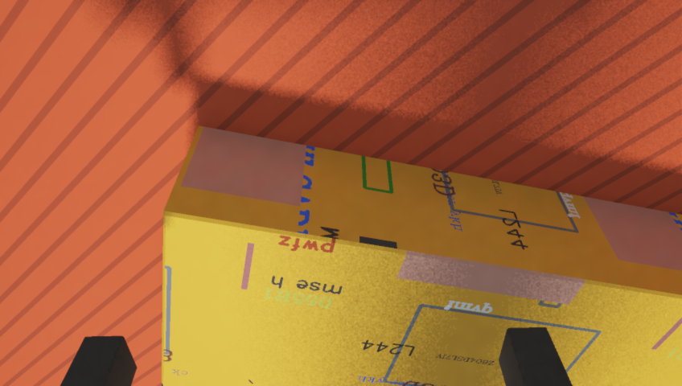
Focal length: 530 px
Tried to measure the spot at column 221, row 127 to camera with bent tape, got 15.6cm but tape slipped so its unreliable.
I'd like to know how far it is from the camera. The distance between the lens and the spot at column 221, row 127 is 17.1cm.
